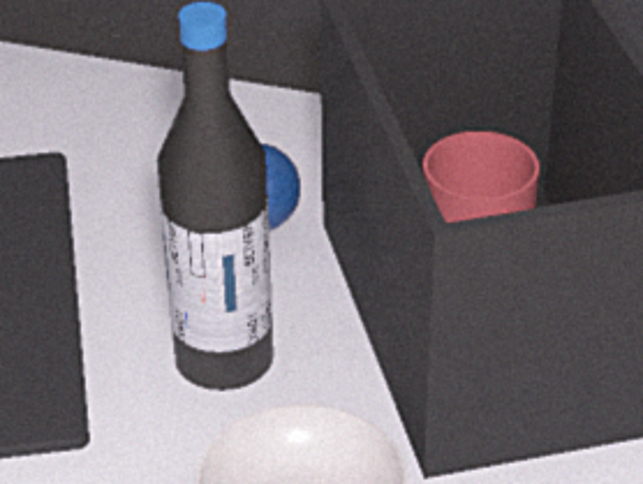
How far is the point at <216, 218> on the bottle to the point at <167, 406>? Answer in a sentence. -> As the crow flies, the point at <216, 218> on the bottle to the point at <167, 406> is 169 mm.
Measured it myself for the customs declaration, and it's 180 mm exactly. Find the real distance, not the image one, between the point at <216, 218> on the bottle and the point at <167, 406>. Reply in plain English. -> Straight-line distance, the point at <216, 218> on the bottle to the point at <167, 406>: 180 mm.
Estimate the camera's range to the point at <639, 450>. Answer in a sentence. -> The camera depth at the point at <639, 450> is 1328 mm.
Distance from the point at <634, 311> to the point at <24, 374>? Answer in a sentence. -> In the real scene, the point at <24, 374> and the point at <634, 311> are separated by 481 mm, point to point.
